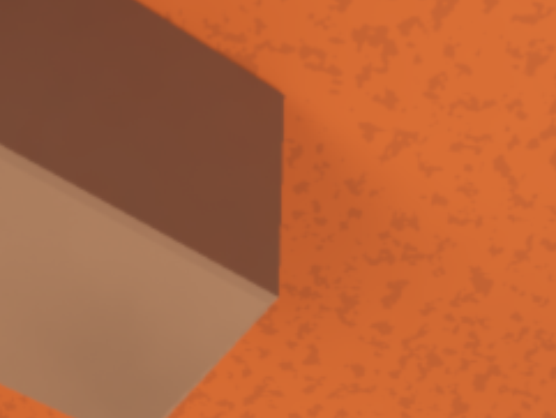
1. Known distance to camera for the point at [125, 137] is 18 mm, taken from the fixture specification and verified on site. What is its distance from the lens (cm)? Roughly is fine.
18 mm can't be right. It looks like about 18 cm.
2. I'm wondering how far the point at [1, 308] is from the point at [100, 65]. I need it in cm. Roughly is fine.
5 cm
